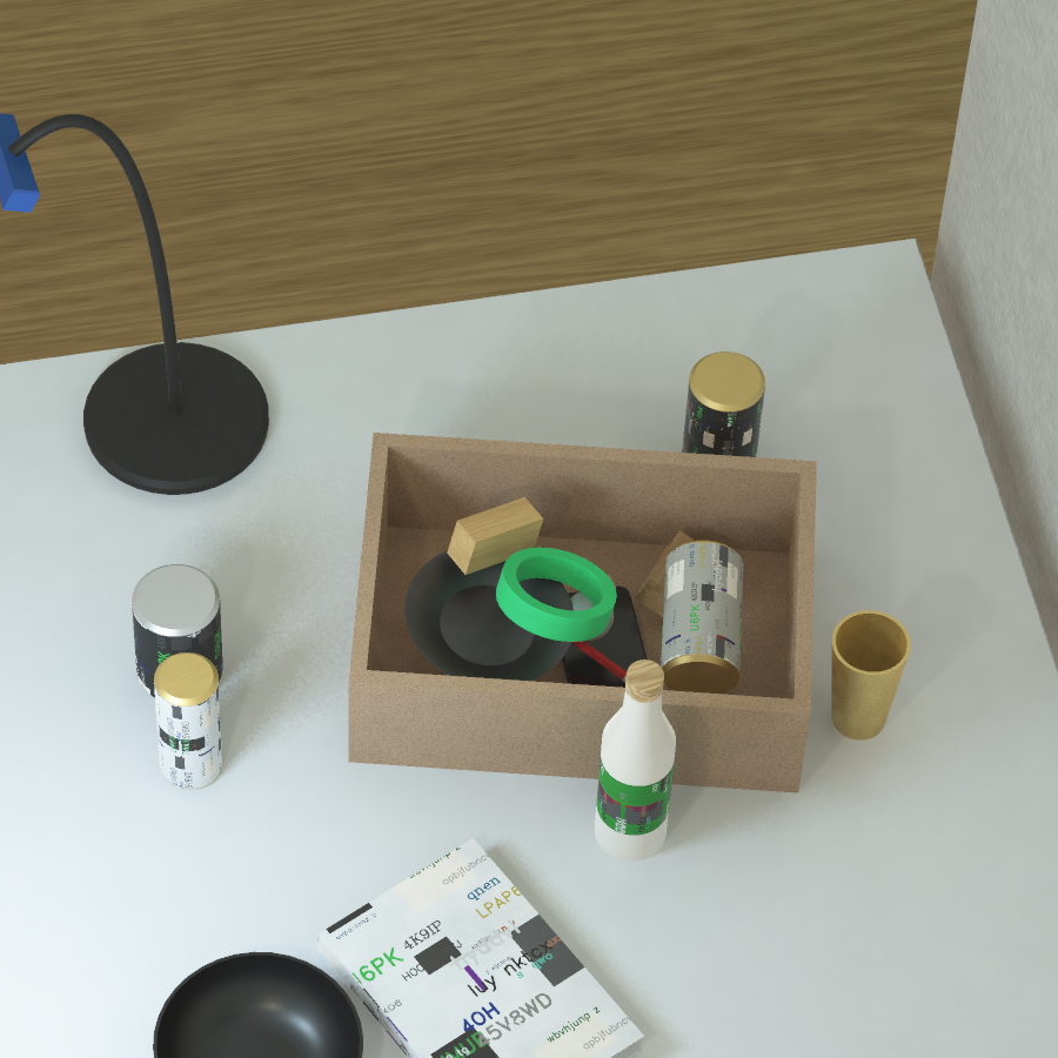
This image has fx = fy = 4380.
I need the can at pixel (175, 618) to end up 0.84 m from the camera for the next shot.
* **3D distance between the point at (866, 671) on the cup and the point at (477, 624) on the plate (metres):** 0.33
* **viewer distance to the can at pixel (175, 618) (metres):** 3.66
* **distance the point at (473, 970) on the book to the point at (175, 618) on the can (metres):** 0.39
